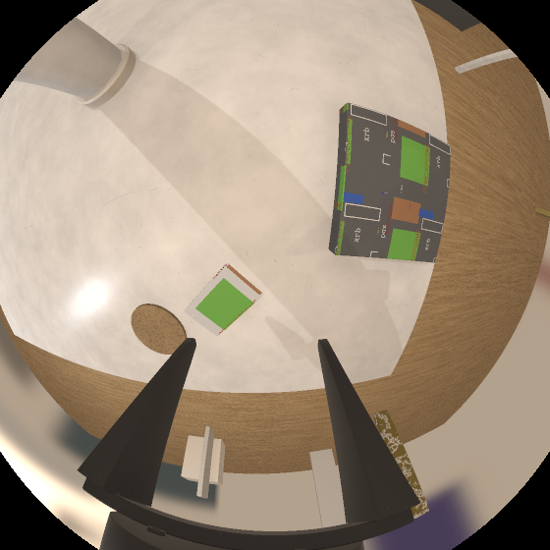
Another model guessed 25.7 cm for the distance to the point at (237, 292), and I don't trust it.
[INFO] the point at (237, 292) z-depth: 22 cm
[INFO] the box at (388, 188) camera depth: 16.2 cm
